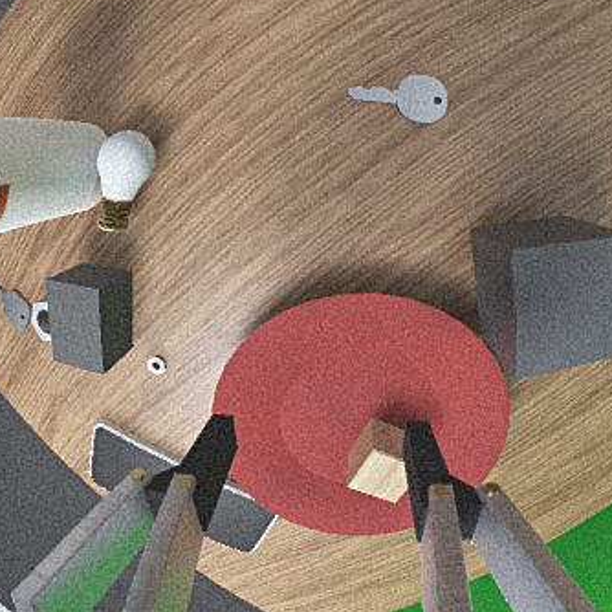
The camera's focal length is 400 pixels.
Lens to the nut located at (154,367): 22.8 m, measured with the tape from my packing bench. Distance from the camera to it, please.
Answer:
It looks closer to 22.8 cm, so I'd double-check that 22.8 m.
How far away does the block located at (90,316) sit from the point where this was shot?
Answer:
Roughly 18.4 cm
